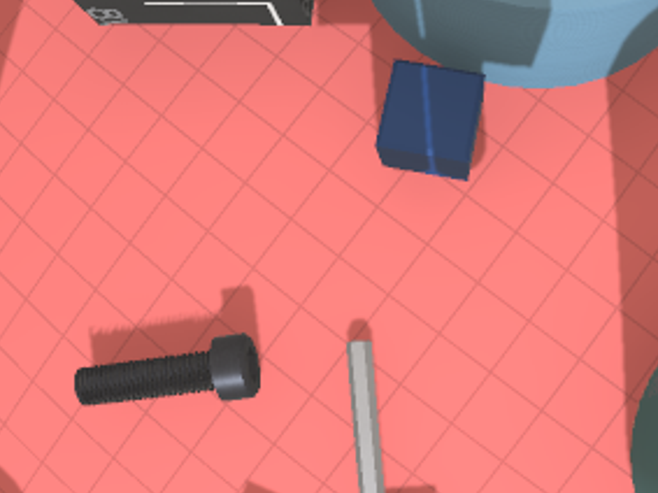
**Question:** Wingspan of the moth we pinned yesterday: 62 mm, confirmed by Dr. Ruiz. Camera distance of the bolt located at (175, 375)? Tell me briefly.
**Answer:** 187 mm from the camera.

